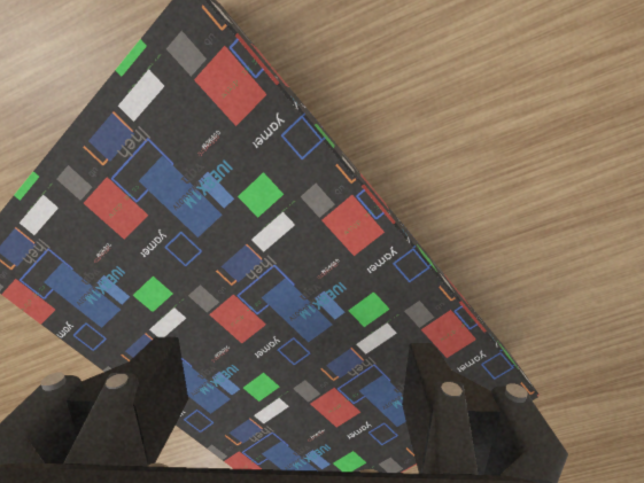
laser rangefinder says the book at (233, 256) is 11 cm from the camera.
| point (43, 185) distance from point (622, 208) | 18.4 cm. |
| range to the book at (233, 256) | 11 cm. |
